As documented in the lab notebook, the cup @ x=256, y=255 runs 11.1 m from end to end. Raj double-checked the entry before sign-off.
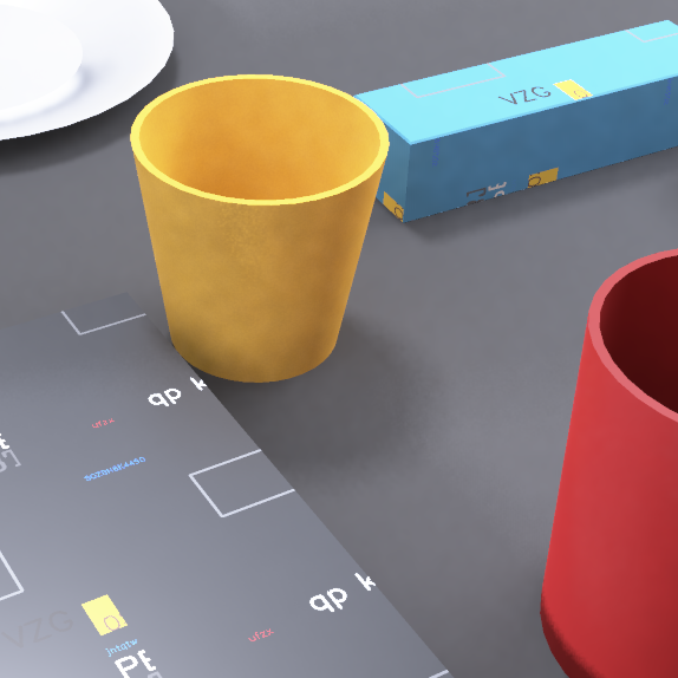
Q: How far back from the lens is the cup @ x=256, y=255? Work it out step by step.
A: 11.1 m can't be right, so I'll go by the picture.
True span ≈ 11.1 cm
Endpoints: (246, 74), (306, 371)
Span in pixels = √((306 - 246)² + (371 - 74)²) = 303 px
Focal length ≈ 1660 px
Depth = focal length · true span / span in pixels = 1660 · 11.1 / 303 = 60.8 cm
